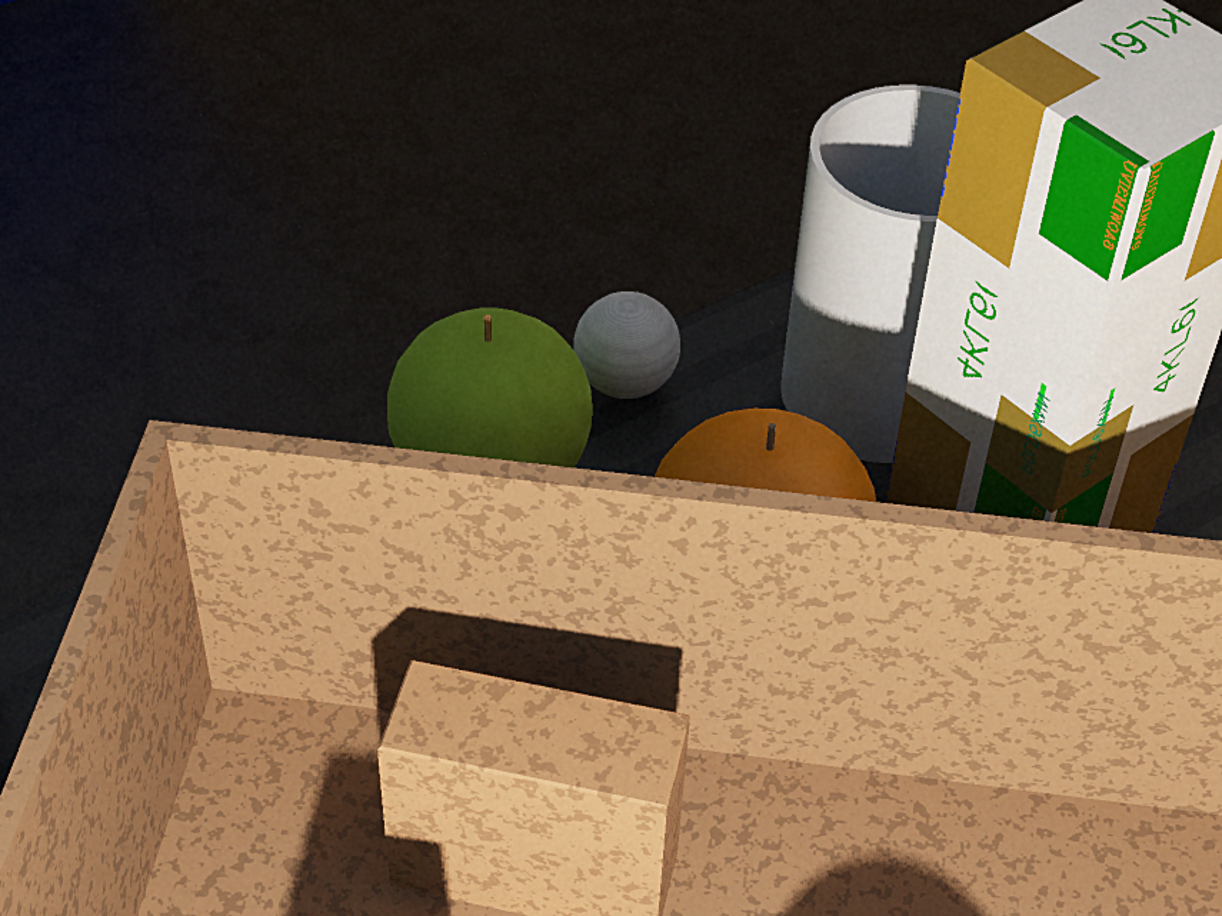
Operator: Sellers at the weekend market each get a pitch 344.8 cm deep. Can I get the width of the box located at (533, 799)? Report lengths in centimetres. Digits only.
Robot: 8.6
